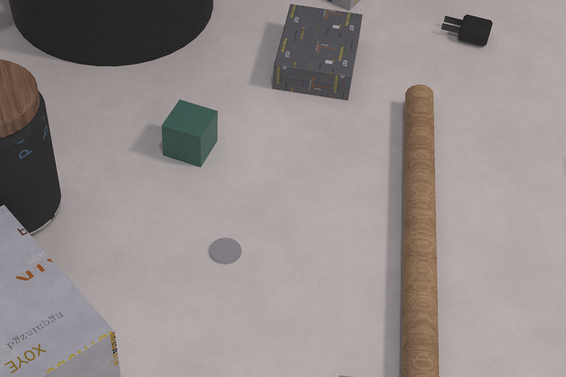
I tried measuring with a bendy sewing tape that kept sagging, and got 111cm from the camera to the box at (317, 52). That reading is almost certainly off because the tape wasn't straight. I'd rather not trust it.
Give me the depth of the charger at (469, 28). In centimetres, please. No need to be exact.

88cm

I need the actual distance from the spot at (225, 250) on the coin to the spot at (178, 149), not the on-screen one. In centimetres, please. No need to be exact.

11cm

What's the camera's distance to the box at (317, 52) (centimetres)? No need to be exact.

83cm

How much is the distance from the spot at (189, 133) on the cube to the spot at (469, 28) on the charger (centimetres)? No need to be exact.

31cm

